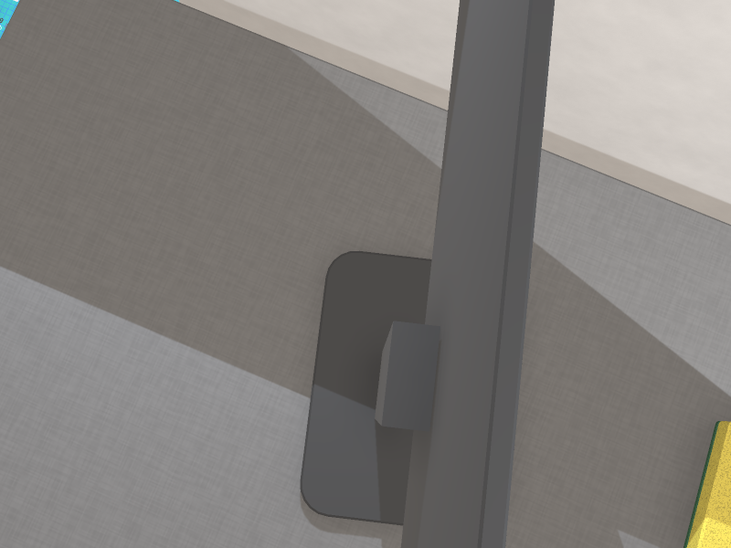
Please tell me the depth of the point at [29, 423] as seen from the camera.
Approximately 28.7 in
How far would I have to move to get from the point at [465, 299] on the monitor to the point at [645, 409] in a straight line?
Approximately 16.8 in
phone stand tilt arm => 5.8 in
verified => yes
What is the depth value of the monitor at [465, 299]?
Approximately 14.4 in
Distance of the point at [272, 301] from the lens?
Approximately 29.4 in
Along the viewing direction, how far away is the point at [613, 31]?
Approximately 31.3 in
